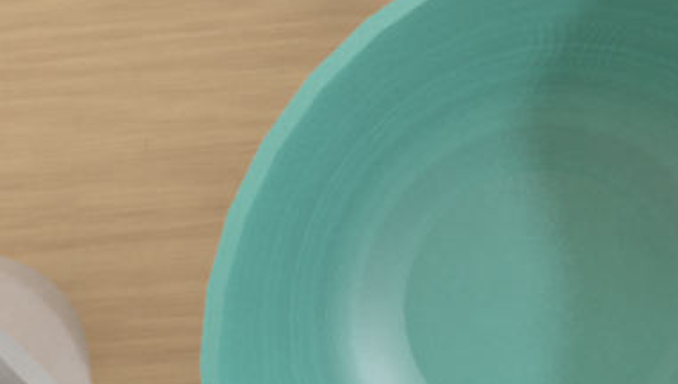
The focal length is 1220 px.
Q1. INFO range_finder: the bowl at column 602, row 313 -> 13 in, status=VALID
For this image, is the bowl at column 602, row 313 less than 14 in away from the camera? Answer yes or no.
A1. yes

